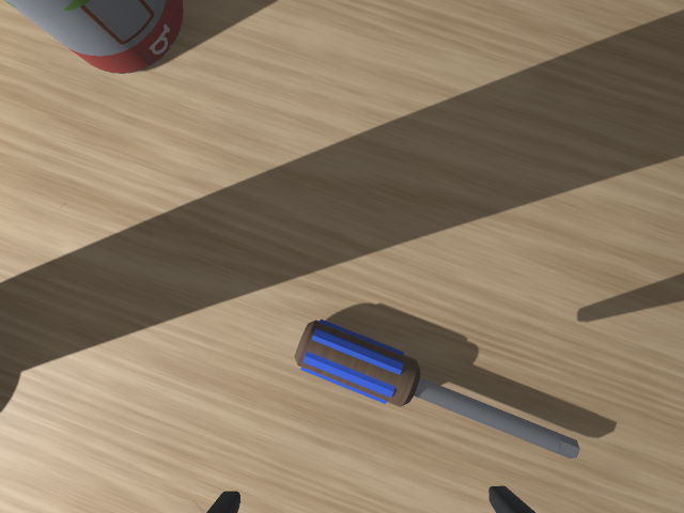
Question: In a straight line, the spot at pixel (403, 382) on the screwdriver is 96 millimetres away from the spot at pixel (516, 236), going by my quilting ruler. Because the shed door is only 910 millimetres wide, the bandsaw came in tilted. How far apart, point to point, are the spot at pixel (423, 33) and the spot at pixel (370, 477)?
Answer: About 236 millimetres.

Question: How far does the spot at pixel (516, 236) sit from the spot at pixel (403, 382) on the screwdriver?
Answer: 96 millimetres.

